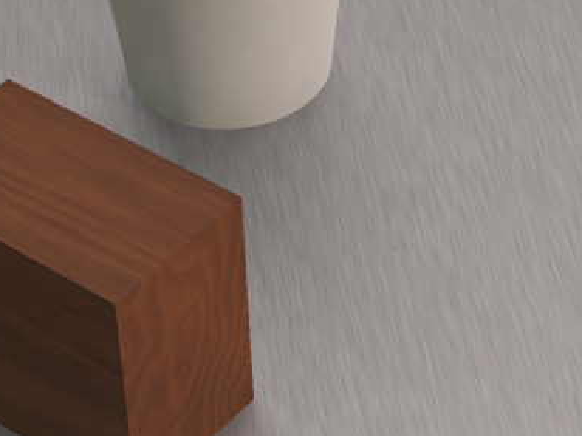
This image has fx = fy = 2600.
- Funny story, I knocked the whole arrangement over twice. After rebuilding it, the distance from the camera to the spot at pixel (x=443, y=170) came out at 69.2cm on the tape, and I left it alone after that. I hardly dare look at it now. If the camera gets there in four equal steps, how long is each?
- 17.3cm
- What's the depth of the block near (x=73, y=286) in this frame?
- Around 57cm
